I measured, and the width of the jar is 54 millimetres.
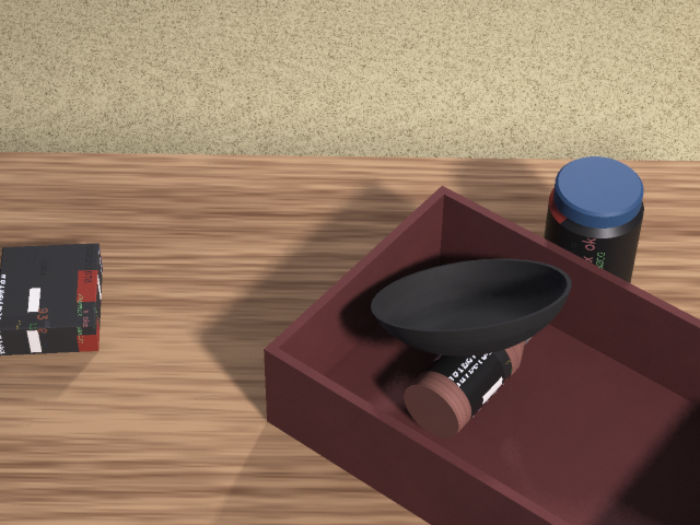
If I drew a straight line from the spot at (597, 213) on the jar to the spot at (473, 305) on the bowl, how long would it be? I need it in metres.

About 0.088 meters.

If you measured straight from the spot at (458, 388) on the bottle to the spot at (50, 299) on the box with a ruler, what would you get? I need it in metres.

About 0.249 meters.

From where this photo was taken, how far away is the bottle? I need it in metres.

About 0.901 meters.

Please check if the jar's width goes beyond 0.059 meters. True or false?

False.

